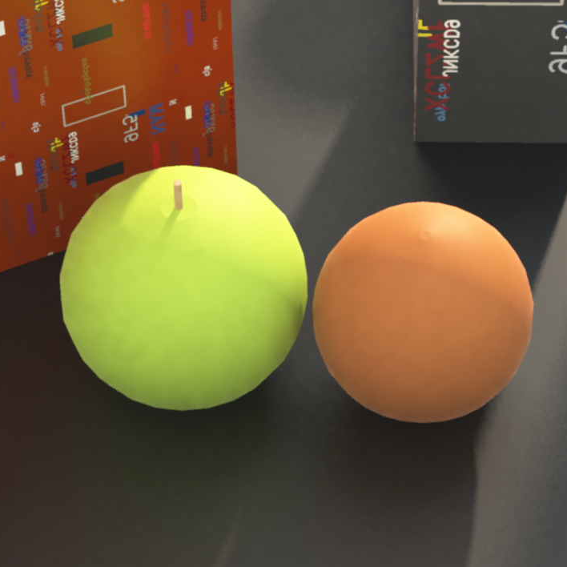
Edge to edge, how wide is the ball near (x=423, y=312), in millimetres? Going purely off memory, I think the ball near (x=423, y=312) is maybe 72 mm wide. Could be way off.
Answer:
65 mm
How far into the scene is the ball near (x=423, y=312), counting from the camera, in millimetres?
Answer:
745 mm
